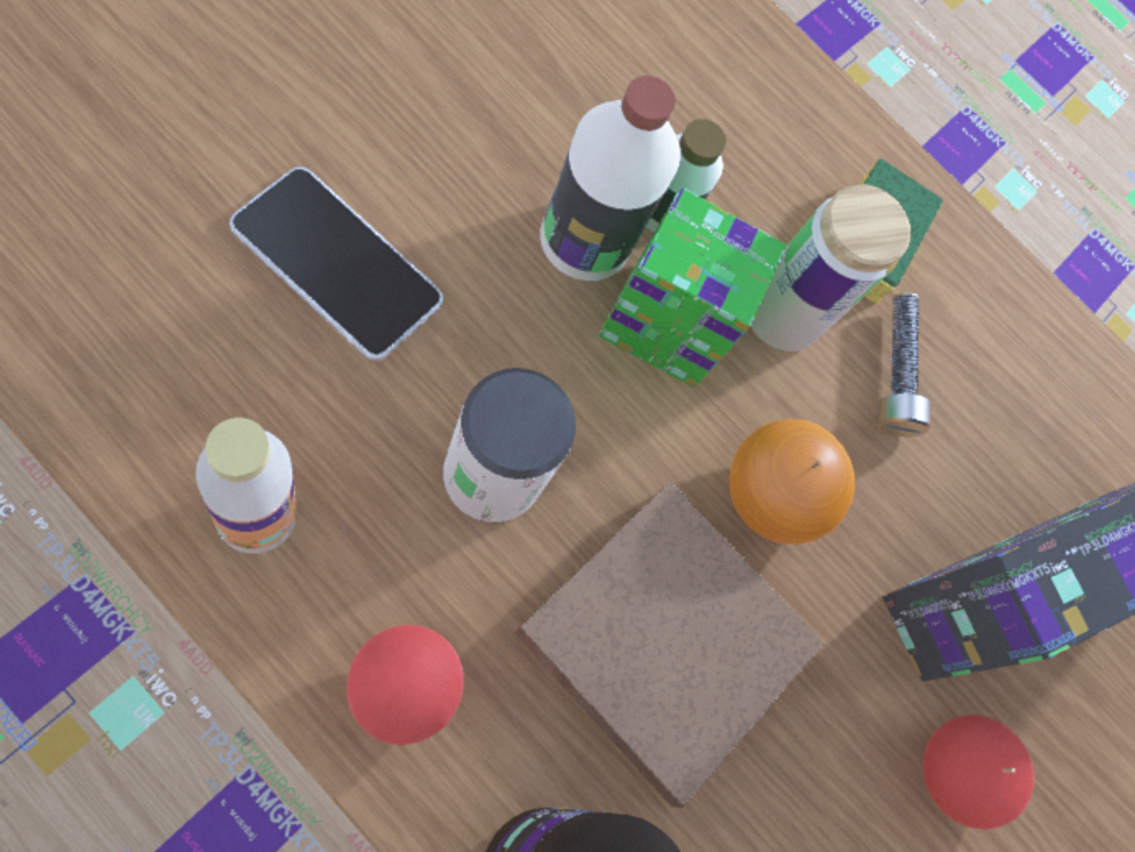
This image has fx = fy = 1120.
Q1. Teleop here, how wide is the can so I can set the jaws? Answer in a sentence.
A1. Edge to edge, the can spans 0.061 m.

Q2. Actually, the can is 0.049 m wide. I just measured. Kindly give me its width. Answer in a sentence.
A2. The true width of the can is 0.049 m.

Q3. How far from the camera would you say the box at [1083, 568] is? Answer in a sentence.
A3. The depth at the box at [1083, 568] is 0.526 m.

